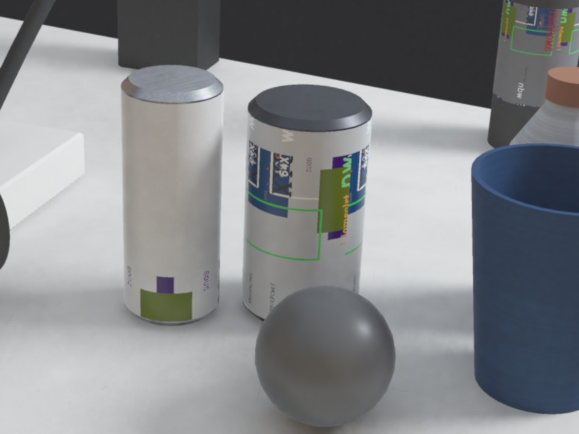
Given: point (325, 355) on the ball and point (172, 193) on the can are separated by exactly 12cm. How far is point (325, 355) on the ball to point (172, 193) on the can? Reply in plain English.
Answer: I get 12cm.
